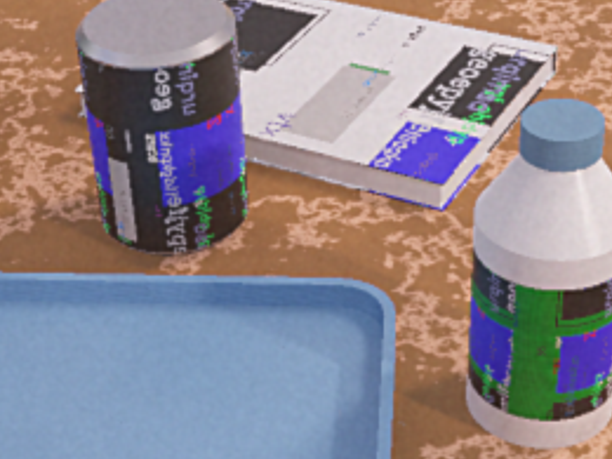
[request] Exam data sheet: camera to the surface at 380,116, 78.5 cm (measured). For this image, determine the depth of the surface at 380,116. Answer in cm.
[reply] 78.5 cm
